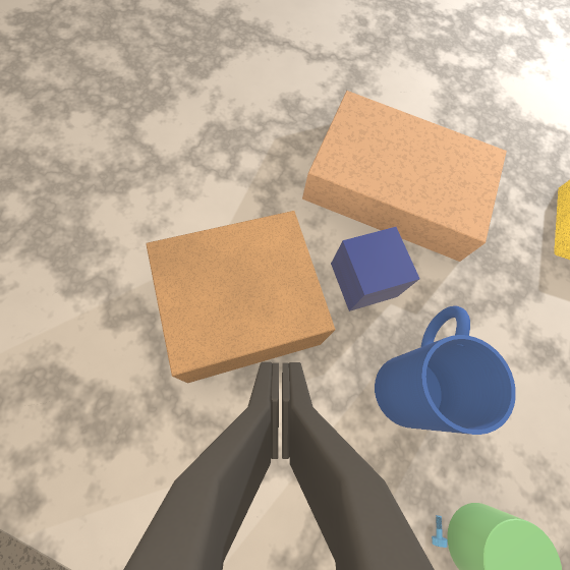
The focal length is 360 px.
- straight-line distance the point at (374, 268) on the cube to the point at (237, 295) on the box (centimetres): 12.7
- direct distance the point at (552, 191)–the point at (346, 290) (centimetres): 30.3
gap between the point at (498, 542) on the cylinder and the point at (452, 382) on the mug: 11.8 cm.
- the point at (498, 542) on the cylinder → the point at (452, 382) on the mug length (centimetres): 11.8
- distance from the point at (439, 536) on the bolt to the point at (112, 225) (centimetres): 42
